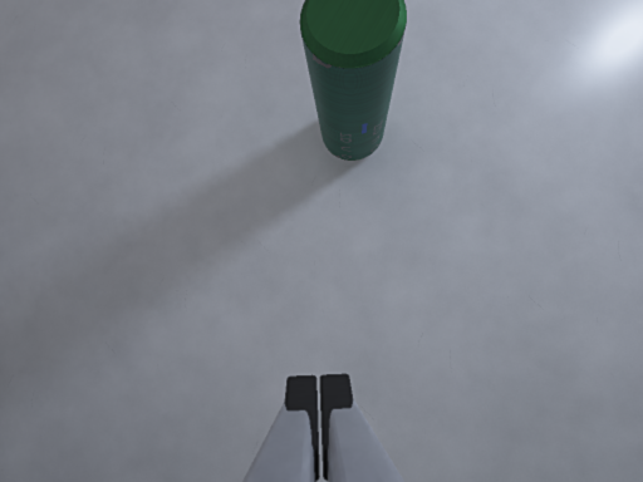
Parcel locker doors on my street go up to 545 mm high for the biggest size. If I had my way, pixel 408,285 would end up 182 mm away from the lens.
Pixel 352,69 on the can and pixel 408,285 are 171 mm apart.
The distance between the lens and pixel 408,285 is 278 mm.
